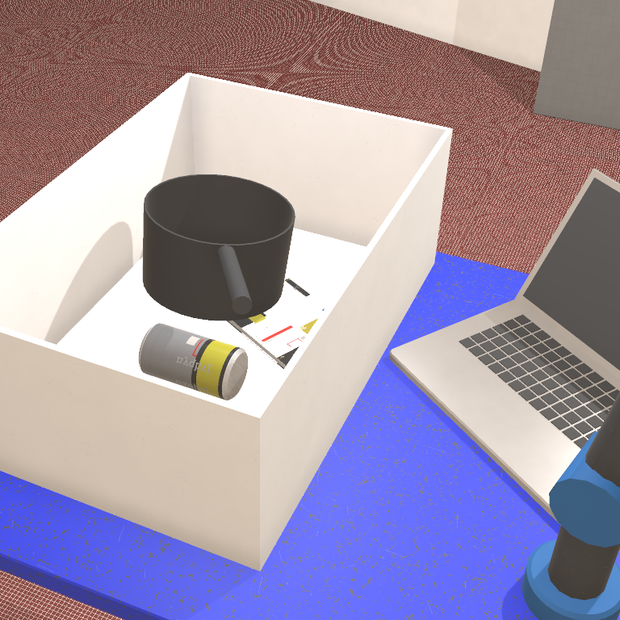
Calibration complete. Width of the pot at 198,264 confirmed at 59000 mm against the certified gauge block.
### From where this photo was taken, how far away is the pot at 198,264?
about 1207 mm

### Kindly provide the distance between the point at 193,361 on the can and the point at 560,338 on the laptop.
about 487 mm

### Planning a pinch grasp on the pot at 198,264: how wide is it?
About 189 mm, going by the photo. Is 59000 mm a typo?

